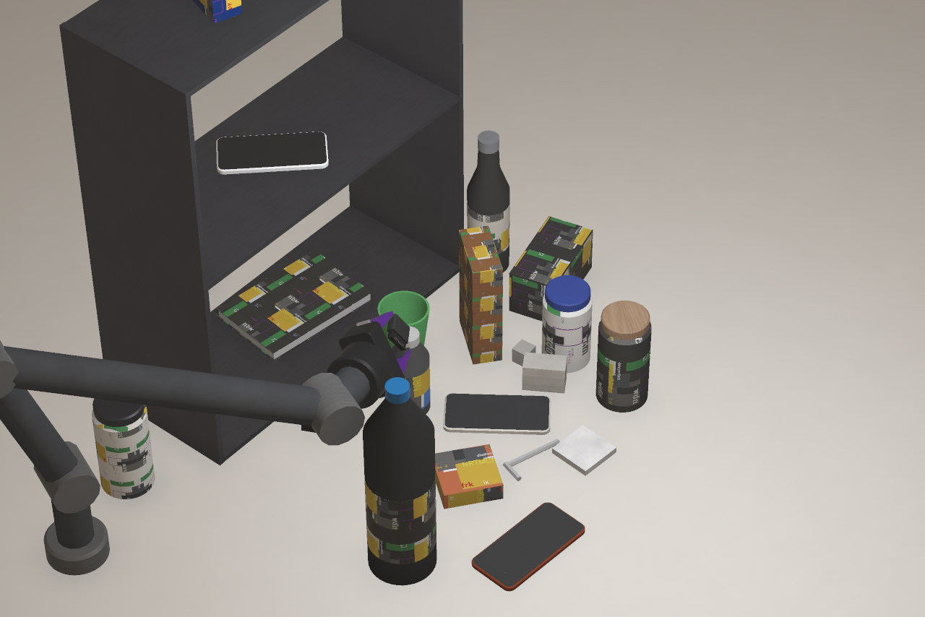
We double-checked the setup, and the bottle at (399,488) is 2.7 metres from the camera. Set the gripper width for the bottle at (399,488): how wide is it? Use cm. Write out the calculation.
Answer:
Distance = 270.0 cm (your figure)
Edge pixels: (365, 481), (435, 480)
Apparent size = sqrt((435 - 365)^2 + (481 - 480)^2) = 70 px
Focal length: about 2740 px
Physical size = distance * apparent size / focal length = 270.0 * 70 / 2740 = 6.9 cm
